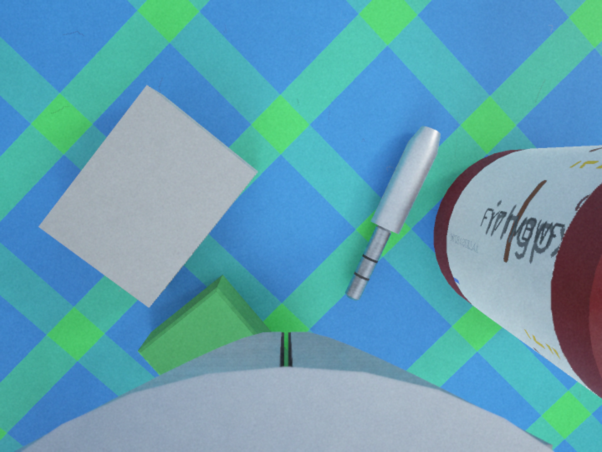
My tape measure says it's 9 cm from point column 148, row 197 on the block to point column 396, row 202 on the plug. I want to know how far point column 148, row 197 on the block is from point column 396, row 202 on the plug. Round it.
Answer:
9 cm.
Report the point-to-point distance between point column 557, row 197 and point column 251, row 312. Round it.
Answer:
12 cm.
